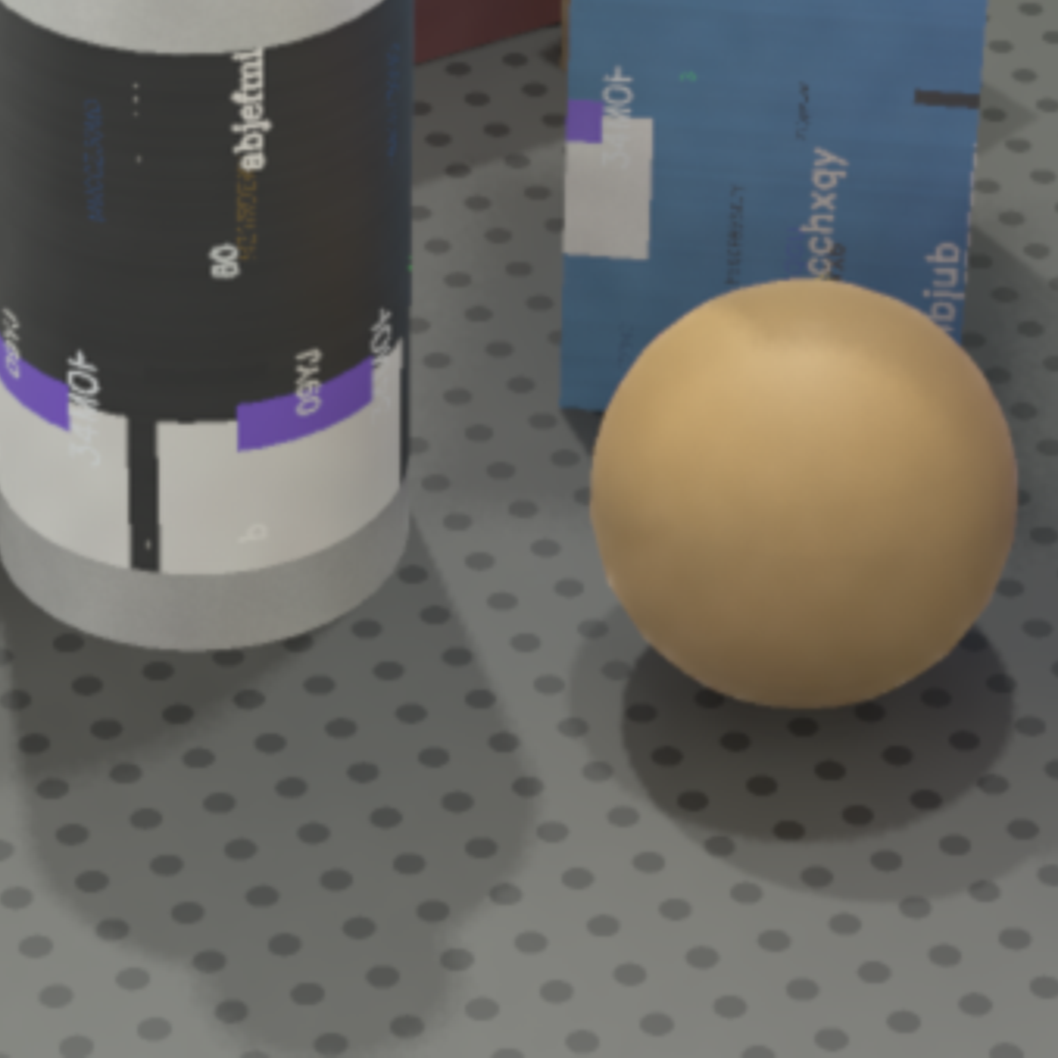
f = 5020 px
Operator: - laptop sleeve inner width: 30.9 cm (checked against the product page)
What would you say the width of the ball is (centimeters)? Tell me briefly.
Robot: Around 6.5 cm, I'd say.
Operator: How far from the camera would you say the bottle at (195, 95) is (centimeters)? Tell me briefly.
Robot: 73.9 cm.
